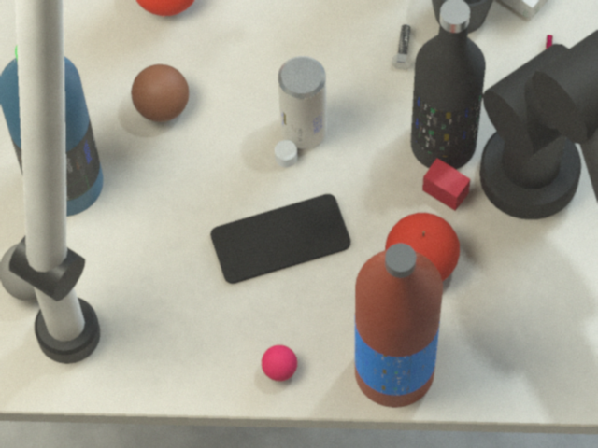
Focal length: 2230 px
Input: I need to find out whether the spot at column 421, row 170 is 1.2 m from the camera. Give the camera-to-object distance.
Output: 2.54 m
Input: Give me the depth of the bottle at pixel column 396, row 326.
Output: 2.21 m
